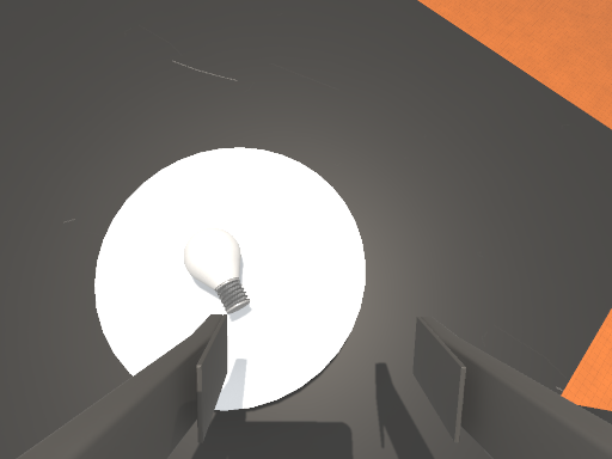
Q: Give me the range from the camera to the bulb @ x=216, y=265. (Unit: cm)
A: About 17.4 centimetres.
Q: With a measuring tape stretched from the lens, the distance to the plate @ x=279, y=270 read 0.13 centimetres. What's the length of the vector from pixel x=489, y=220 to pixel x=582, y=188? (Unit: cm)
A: About 7.4 centimetres.
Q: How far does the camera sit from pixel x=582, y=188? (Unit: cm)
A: About 23.6 centimetres.
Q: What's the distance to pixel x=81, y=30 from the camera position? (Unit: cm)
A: About 25.9 centimetres.
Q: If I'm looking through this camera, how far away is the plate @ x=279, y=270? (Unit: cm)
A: 0.13 centimetres can't be right. It looks like about 20.2 centimetres.
